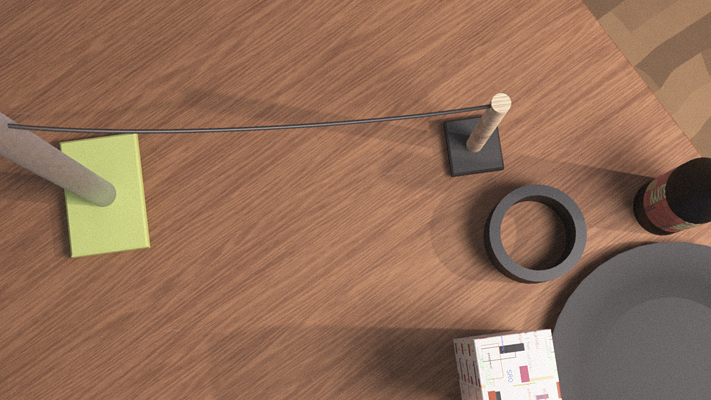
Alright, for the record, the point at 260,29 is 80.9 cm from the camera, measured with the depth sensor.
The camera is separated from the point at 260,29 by 80.9 cm.
